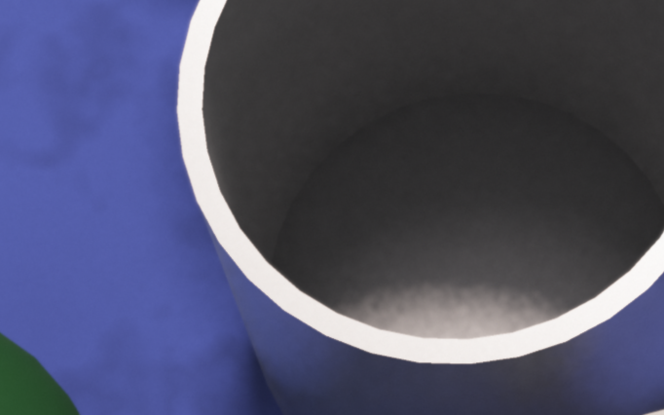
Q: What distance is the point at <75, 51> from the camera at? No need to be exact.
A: 52 centimeters
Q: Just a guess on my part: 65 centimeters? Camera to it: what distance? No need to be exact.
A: 52 centimeters
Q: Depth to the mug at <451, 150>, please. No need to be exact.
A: 50 centimeters
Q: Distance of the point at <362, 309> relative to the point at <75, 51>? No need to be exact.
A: 6 centimeters
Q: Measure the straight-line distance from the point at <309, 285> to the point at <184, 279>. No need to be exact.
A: 2 centimeters
